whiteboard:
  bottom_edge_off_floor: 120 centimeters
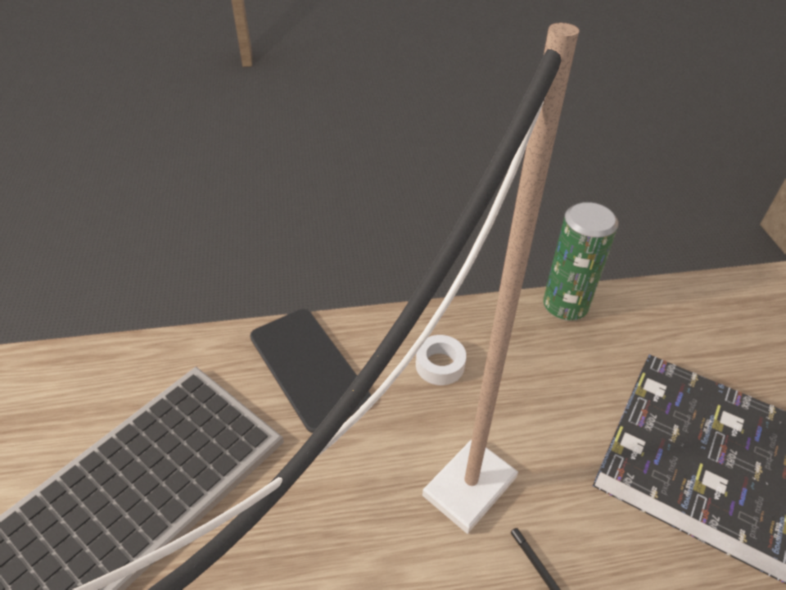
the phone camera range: 66.9 centimeters
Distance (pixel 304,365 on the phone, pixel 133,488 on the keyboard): 19.8 centimeters
